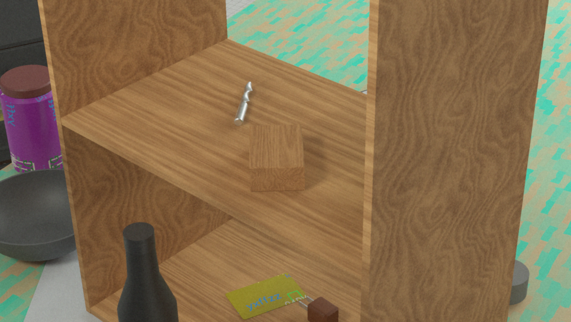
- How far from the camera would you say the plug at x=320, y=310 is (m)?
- 1.186 metres
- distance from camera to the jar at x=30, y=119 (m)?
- 1.436 metres
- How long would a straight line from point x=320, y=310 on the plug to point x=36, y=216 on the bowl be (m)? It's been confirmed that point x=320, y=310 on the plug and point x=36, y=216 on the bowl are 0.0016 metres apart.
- About 0.443 metres, going by the photo. Is 0.0016 metres a typo?
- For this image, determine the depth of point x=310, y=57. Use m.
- 1.8 metres
